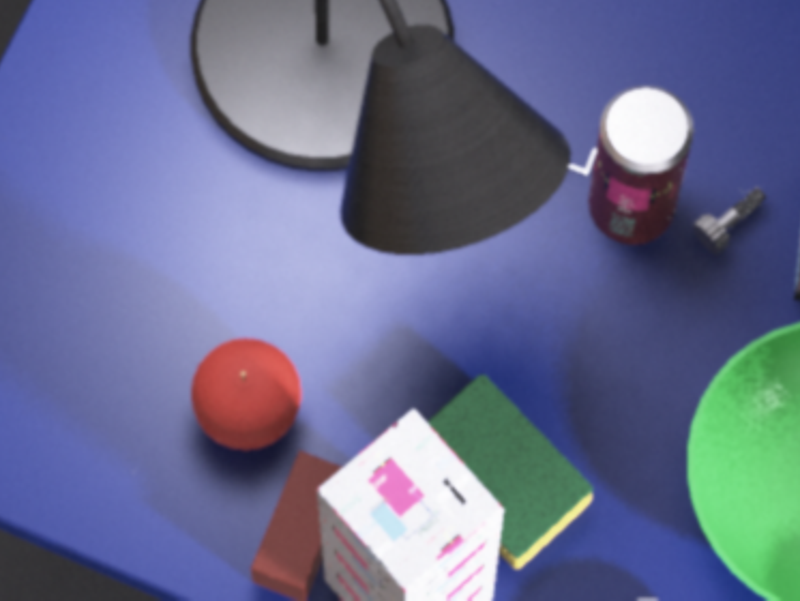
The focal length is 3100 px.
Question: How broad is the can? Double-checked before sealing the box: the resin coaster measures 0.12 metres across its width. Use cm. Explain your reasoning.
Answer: Depth ~ 177.0 cm
Endpoints: (596, 156), (682, 173)
Apparent size = sqrt((682 - 596)**2 + (173 - 156)**2) = 88 px
Real size = depth * apparent size / focal length = 177.0 * 88 / 3100 = 5.0 cm
